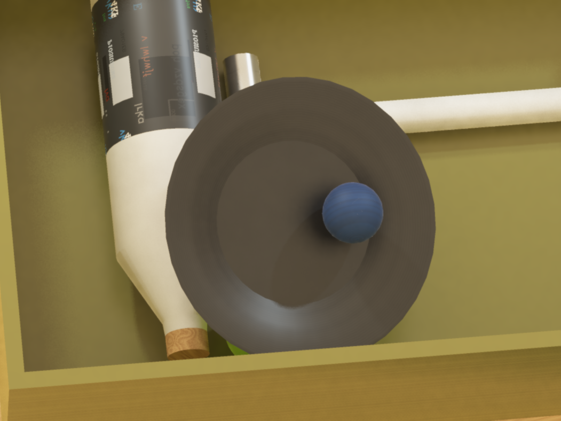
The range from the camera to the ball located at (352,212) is 2.18 m.
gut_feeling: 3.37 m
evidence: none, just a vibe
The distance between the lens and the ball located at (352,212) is 2.18 m.
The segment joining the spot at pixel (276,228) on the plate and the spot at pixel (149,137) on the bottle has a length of 0.12 m.
